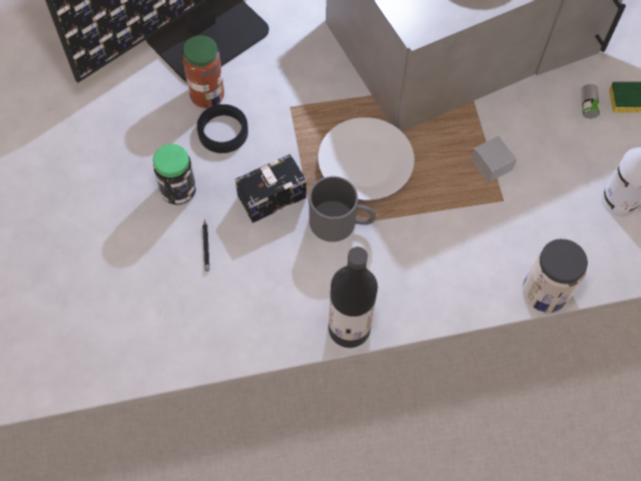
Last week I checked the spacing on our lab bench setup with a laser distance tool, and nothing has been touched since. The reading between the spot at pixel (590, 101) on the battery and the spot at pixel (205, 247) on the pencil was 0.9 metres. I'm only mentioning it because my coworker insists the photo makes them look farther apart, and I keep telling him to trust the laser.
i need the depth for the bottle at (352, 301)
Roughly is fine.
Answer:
About 1.6 metres
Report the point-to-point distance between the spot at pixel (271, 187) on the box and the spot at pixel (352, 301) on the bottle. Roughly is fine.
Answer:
About 0.4 metres
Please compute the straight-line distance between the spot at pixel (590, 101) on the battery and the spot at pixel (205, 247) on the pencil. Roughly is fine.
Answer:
0.9 metres
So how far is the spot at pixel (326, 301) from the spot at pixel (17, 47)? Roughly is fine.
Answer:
About 0.9 metres
